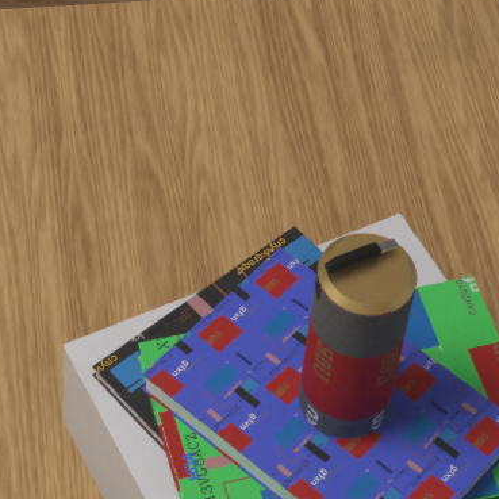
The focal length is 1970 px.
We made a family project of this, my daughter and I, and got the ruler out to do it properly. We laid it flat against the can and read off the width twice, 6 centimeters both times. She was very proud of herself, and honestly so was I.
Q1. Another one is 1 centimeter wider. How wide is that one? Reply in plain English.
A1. It works out to 7 centimeters.

